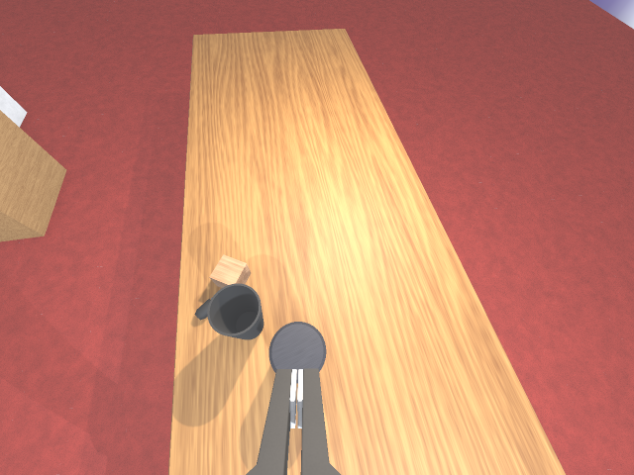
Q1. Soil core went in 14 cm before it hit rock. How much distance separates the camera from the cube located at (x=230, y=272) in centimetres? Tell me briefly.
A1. I'd say 45 cm.

